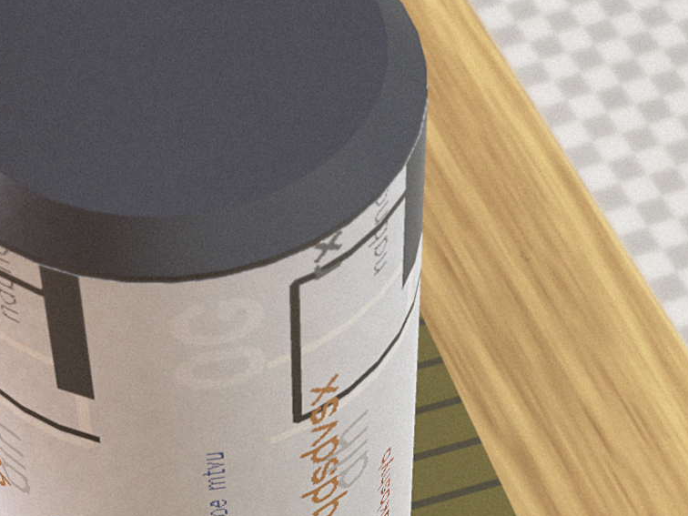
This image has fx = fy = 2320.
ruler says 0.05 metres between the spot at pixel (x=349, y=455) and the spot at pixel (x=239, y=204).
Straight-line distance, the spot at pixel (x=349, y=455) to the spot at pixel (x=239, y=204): 0.05 metres.
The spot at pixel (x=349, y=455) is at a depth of 0.28 metres.
